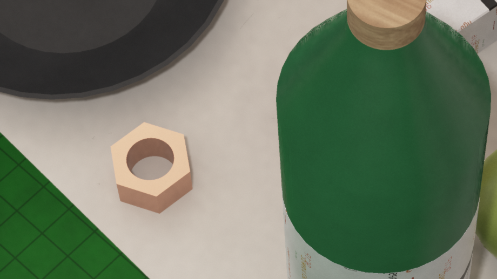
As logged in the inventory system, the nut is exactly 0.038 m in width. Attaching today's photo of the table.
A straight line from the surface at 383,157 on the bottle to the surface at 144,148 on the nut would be 0.295 m long.
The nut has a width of 0.038 m.
